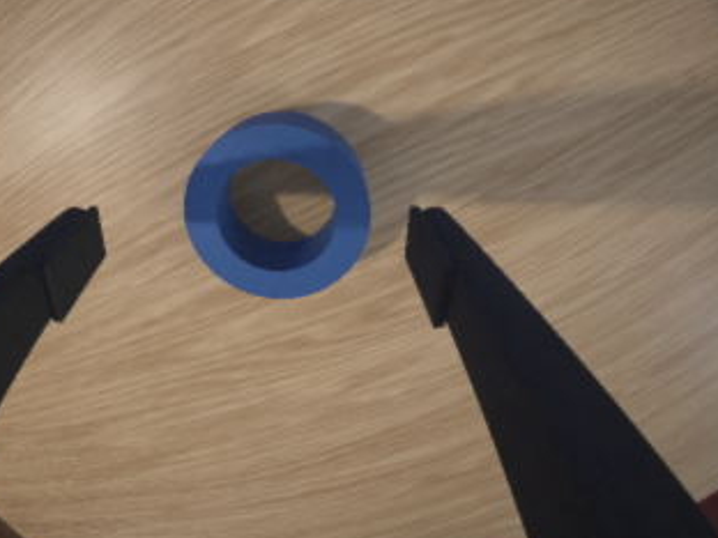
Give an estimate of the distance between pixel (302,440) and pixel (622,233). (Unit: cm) About 14.5cm
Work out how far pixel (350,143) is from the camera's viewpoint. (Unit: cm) About 13.5cm
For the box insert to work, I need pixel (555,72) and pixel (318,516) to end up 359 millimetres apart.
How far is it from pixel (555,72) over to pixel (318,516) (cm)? About 21.6cm
